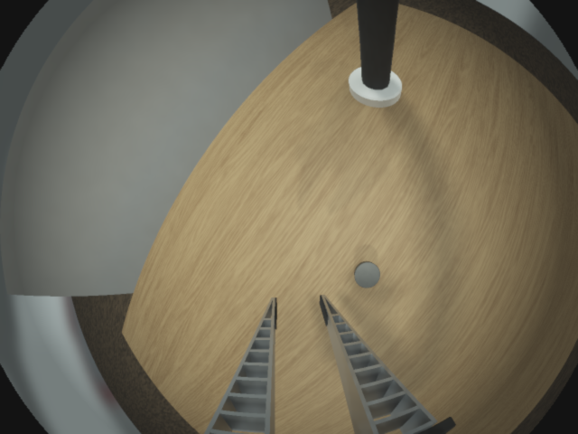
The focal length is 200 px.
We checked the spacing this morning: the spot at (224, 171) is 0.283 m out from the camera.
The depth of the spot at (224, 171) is 0.283 m.
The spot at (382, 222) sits 0.205 m from the camera.
